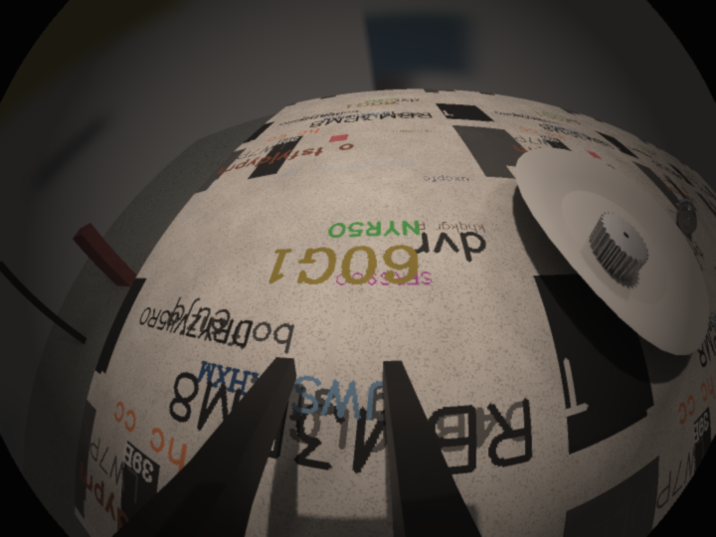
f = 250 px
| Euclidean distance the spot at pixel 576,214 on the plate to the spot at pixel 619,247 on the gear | 5.6 cm. |
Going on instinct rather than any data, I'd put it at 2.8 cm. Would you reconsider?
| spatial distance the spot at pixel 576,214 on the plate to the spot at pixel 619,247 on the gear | 5.6 cm. |
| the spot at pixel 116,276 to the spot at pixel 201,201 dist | 213.3 cm. |
